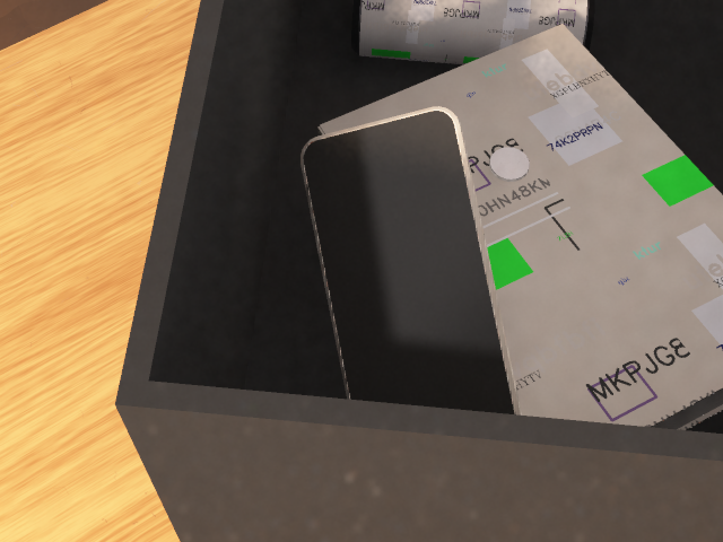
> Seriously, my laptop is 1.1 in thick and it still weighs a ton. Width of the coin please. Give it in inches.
~0.7 in
